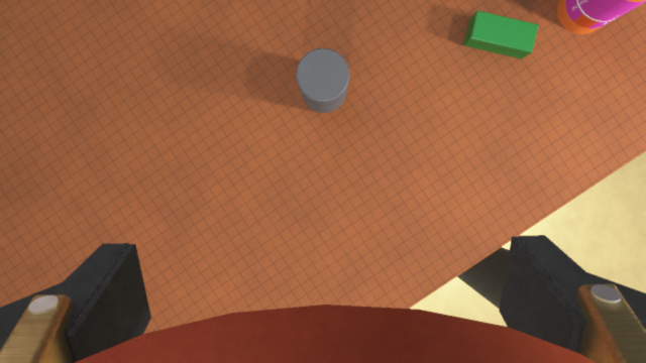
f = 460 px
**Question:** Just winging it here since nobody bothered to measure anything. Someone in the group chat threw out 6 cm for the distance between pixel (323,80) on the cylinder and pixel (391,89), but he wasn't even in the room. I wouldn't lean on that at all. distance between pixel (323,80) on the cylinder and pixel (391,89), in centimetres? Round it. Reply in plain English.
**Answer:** They're about 8 cm apart.

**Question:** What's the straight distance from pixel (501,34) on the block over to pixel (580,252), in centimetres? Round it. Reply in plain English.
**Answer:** The distance is about 88 cm.

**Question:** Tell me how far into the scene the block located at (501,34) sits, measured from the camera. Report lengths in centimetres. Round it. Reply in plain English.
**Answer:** Its depth is about 38 cm.

